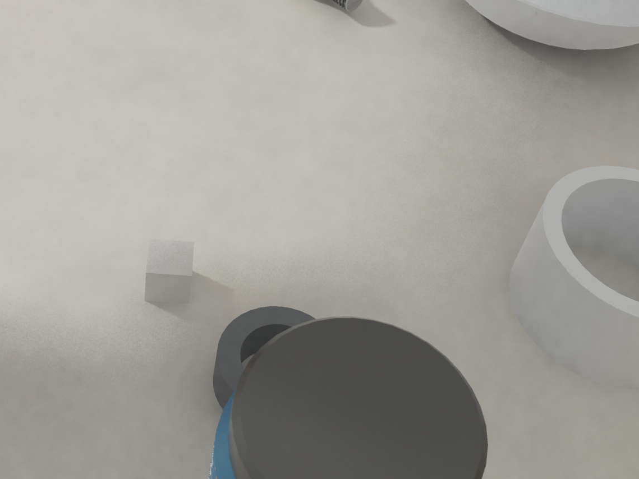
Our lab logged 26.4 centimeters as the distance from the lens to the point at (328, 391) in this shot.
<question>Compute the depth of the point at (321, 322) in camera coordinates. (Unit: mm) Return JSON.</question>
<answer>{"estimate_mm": 279}</answer>
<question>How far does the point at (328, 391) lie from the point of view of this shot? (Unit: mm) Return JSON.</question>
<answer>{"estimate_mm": 264}</answer>
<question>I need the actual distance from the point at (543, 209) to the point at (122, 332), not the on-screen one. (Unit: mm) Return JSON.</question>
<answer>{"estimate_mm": 201}</answer>
